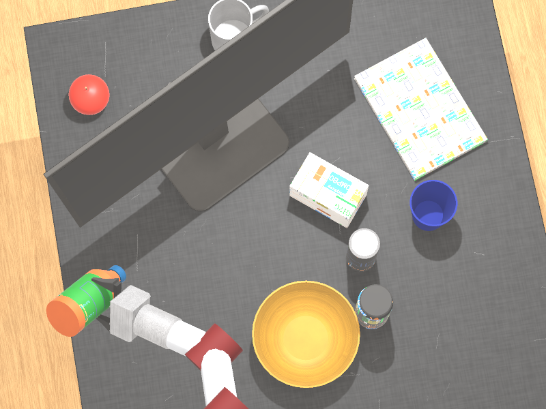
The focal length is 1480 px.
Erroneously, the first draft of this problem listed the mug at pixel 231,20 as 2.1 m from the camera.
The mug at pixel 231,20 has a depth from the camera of 2.7 m.
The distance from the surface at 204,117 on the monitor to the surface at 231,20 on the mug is 0.3 m.
